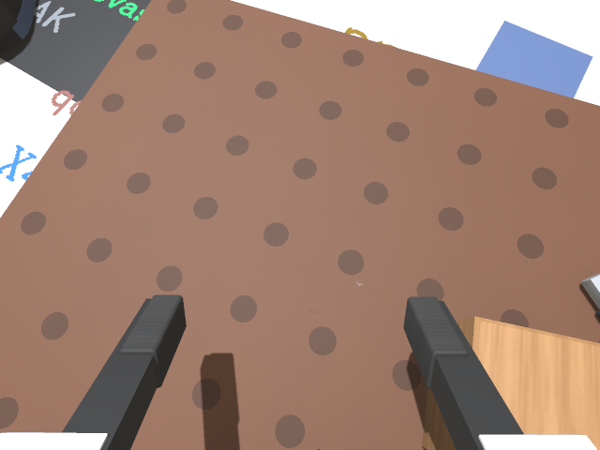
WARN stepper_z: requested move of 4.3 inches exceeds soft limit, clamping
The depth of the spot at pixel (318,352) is 5.8 inches.
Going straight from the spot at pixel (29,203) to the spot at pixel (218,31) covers 4.8 inches.
